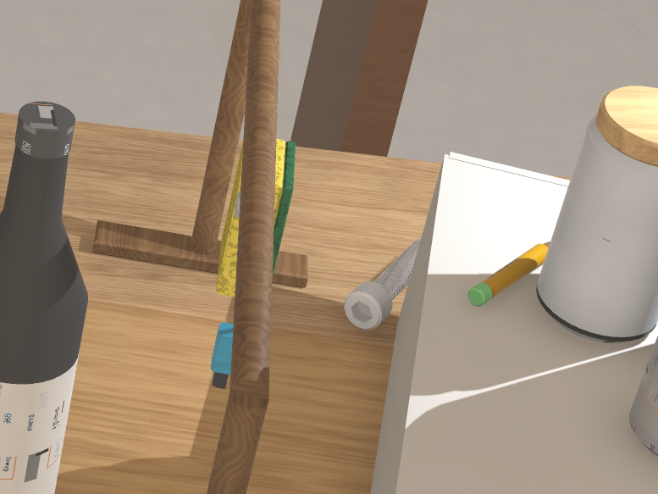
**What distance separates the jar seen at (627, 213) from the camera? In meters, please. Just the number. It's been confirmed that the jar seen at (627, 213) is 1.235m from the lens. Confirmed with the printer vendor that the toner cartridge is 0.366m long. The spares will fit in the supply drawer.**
1.235

